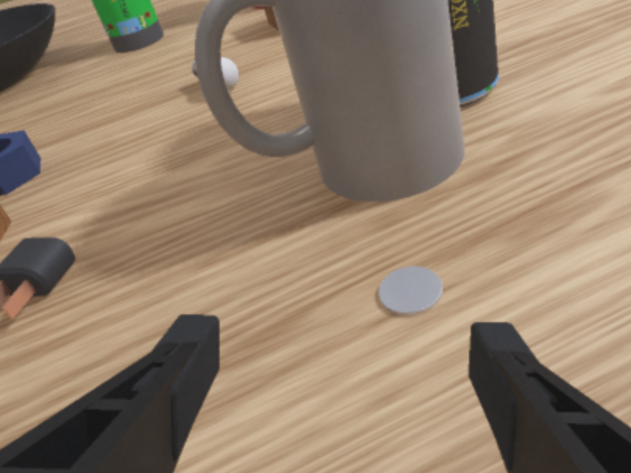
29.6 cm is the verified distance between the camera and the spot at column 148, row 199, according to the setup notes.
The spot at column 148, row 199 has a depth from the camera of 29.6 cm.
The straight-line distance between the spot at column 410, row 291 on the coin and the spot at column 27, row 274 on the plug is 15.5 cm.
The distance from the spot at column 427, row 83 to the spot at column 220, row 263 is 10.9 cm.
